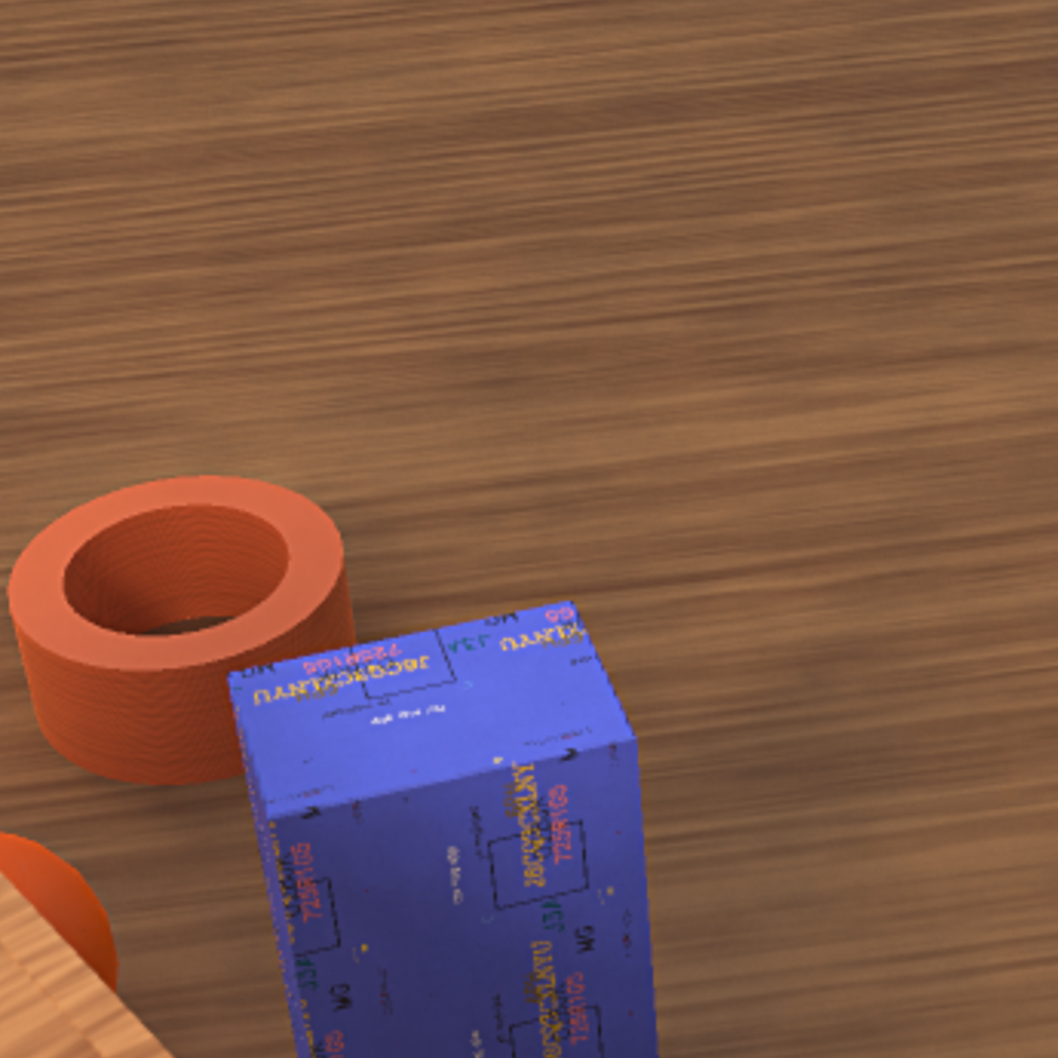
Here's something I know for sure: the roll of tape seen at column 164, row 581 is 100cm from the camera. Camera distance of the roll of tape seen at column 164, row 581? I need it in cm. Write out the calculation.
Distance from the camera ~ 100.0 cm (your figure)
So the depth is 100.0 cm.
